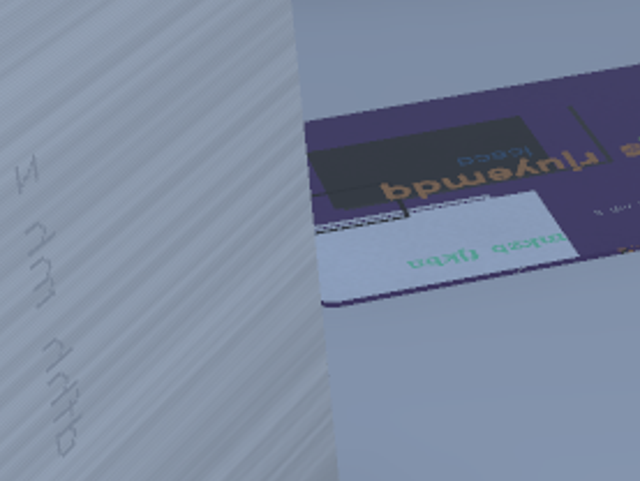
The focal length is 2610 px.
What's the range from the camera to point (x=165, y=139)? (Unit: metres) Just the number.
0.219
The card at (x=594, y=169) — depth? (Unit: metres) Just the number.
0.355
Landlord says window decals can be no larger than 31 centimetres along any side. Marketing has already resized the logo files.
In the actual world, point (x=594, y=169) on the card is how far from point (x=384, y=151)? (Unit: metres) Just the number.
0.031
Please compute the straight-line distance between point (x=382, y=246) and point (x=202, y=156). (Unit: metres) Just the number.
0.118
